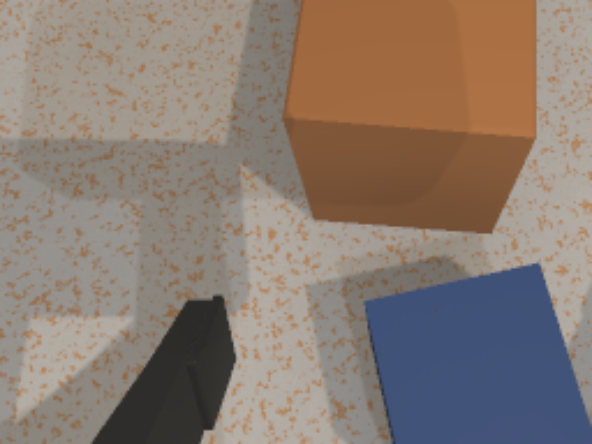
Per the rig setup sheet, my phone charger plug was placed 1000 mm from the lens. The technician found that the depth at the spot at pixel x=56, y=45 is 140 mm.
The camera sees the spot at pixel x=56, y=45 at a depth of 140 mm.
